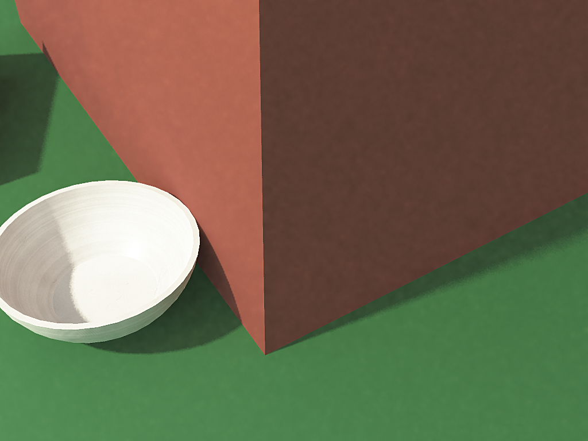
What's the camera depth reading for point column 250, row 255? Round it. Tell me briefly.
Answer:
Seen from the camera, point column 250, row 255 lies at a depth of 0.28 m.
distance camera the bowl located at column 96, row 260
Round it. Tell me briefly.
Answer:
The distance from the camera to the bowl located at column 96, row 260 is 0.35 m.
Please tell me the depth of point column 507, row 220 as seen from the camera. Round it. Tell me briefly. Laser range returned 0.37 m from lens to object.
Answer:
In camera coordinates, point column 507, row 220 has a depth of 0.37 m.
